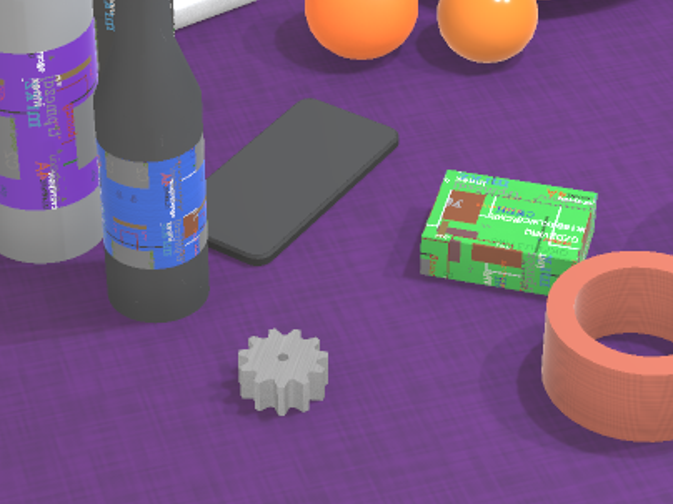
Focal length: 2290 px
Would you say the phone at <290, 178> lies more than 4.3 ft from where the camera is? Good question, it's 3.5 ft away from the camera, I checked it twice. no
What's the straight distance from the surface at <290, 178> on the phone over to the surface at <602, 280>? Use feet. approx. 0.6 ft
